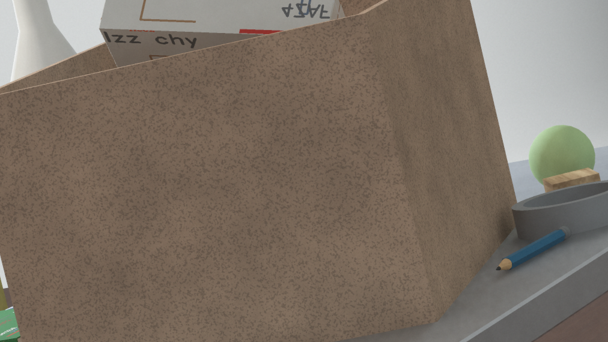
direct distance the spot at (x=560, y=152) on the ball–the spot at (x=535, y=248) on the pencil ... 0.3 m
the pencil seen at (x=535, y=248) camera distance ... 2.25 m
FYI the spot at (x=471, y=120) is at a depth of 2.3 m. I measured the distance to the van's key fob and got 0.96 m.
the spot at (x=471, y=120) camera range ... 2.3 m
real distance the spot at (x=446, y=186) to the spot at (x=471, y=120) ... 0.15 m
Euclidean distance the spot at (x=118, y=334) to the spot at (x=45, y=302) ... 0.06 m
